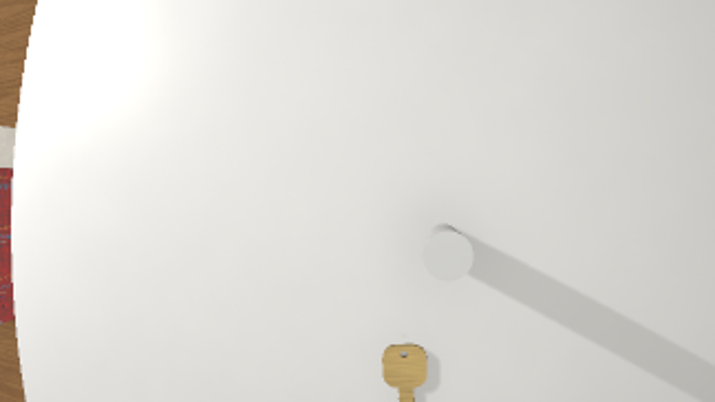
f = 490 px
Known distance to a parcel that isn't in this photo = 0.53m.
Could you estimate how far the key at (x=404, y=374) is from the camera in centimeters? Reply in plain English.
Somewhere near 23.5 centimeters.
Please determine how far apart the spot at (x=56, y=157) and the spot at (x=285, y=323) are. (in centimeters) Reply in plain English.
Just about 18.4 centimeters.
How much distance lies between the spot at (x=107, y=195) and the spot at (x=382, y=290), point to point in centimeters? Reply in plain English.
That's roughly 17.2 centimeters.
